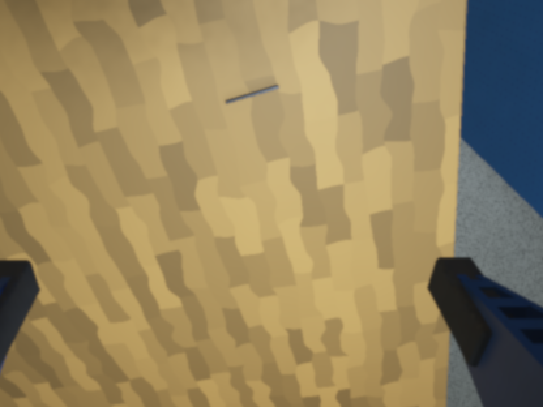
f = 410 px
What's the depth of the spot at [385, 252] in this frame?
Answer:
approx. 0.404 meters
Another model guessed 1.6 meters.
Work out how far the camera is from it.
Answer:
approx. 0.404 meters
